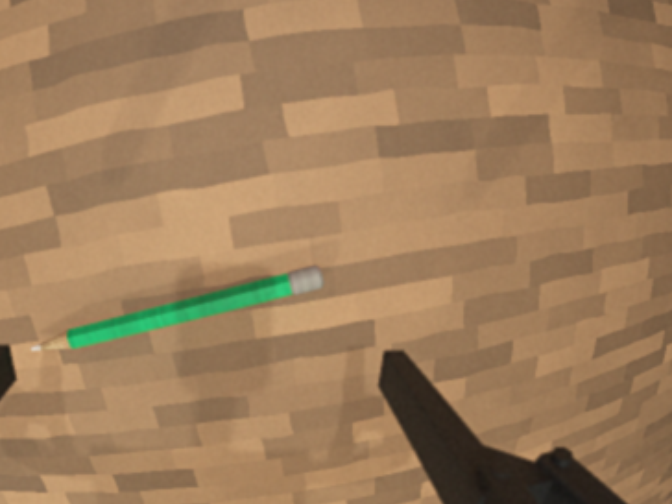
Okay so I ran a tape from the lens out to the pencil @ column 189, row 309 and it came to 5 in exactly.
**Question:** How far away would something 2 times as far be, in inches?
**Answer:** 10 in.

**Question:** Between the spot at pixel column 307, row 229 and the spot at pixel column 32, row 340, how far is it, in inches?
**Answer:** Roughly 4 in.

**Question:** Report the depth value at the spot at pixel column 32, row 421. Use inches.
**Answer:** Roughly 5 in.

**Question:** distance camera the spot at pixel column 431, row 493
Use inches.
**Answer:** Roughly 7 in.

